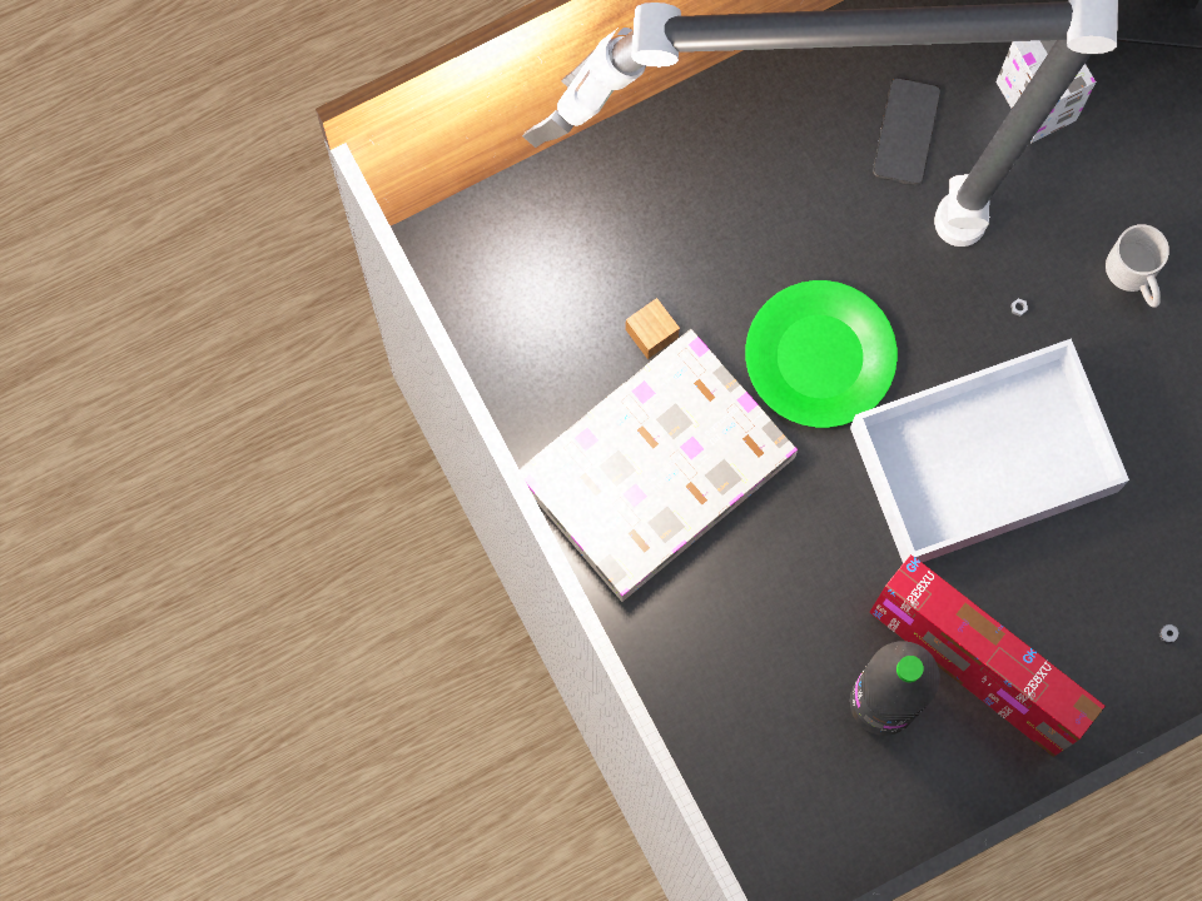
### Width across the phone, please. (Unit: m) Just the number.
0.07

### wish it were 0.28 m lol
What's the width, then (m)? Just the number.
0.07

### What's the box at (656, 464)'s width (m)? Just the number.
0.3

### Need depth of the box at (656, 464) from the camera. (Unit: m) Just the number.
3.6

